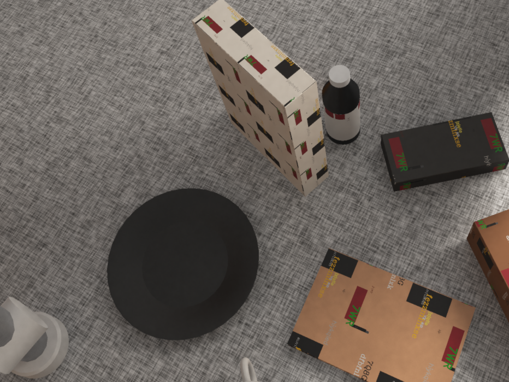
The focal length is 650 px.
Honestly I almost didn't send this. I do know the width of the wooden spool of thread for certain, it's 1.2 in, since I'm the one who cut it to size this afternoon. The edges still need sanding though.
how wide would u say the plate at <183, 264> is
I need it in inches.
Around 9.2 in.
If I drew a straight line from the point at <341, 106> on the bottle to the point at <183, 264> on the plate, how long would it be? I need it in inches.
Around 13.4 in.
